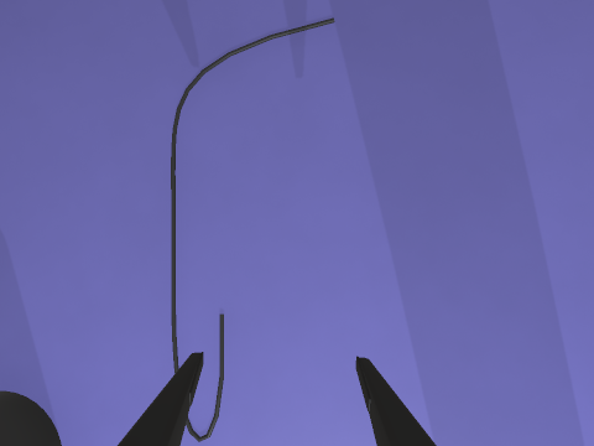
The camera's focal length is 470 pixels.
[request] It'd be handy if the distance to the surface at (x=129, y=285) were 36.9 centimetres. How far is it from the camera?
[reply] approximately 30.3 centimetres
